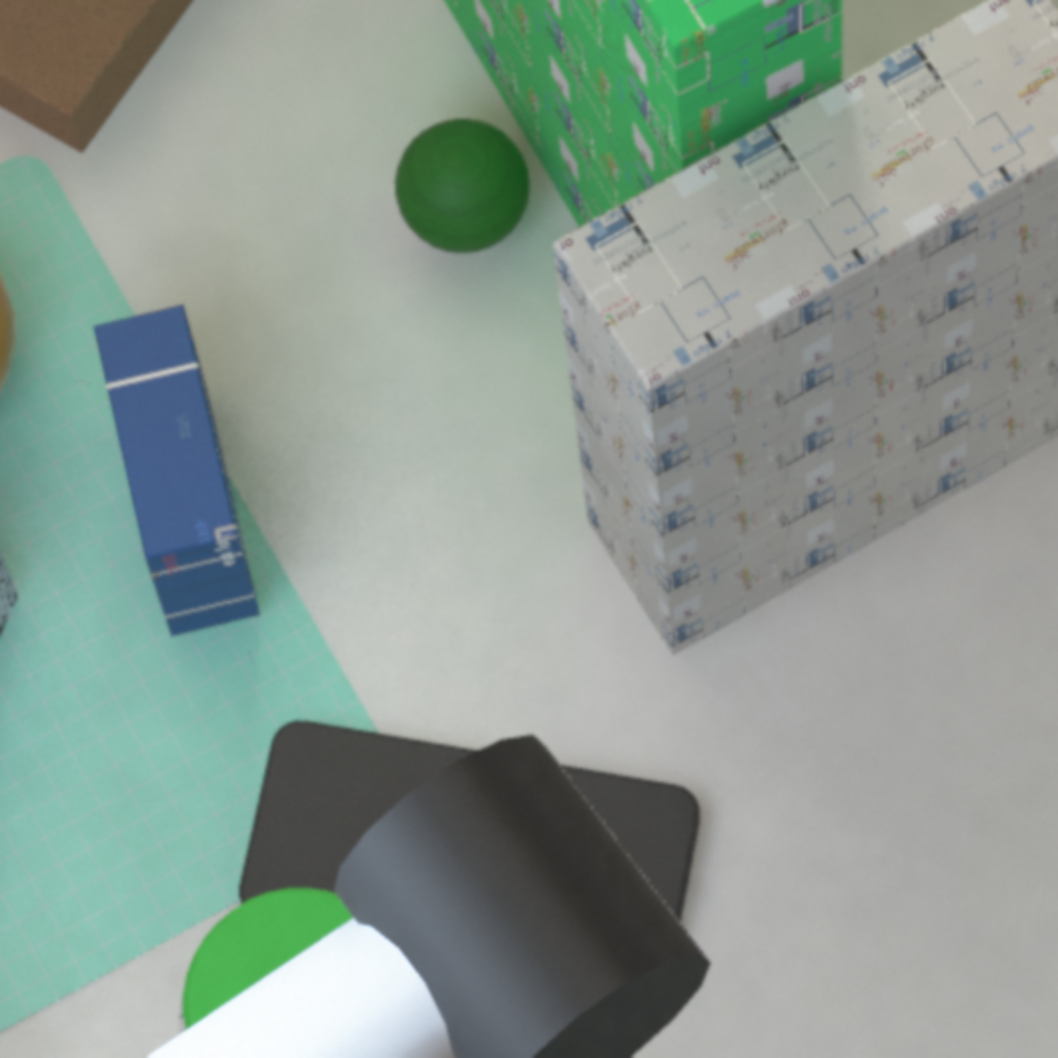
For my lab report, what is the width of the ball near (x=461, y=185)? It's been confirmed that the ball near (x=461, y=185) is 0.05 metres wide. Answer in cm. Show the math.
Actual size = 5.0 cm, as given
So the width is 5.0 cm.
